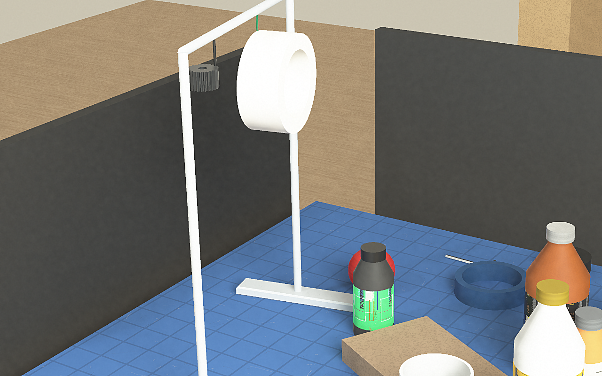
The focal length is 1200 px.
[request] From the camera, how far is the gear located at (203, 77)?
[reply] 1.22 metres
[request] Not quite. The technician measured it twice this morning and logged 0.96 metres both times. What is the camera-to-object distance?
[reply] 0.96 metres
